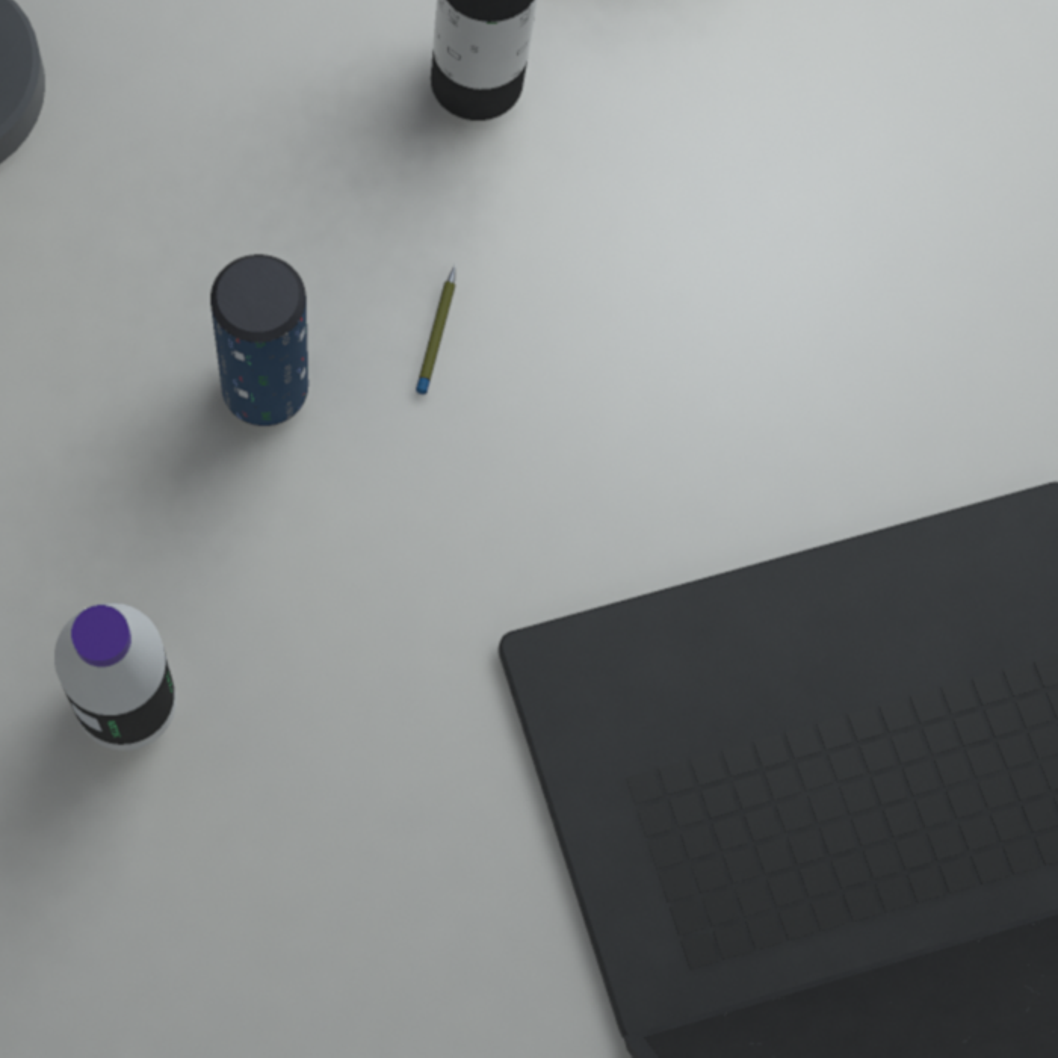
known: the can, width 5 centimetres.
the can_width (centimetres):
5
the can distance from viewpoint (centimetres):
113
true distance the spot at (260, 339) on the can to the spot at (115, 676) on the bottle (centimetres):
20
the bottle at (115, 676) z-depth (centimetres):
108
